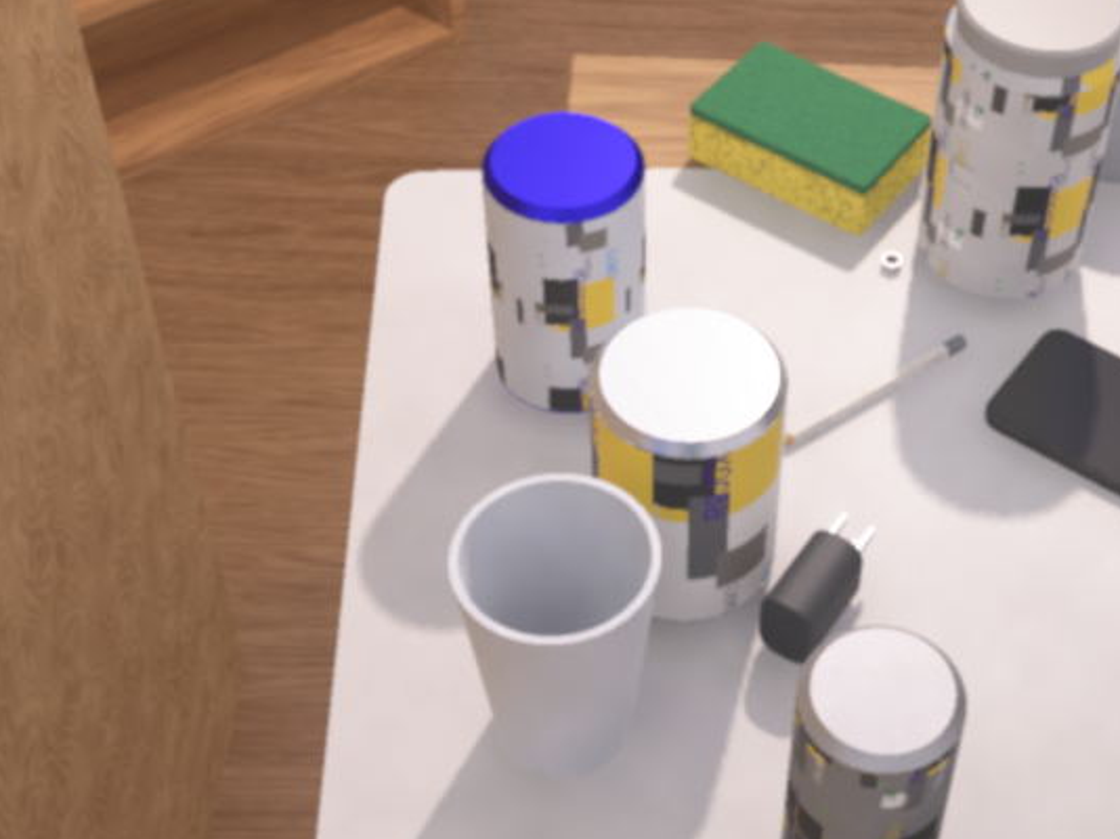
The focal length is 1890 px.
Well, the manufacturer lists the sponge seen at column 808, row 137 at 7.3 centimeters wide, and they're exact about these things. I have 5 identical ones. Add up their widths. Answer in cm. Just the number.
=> 36.5
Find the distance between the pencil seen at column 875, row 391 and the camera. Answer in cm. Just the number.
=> 84.2
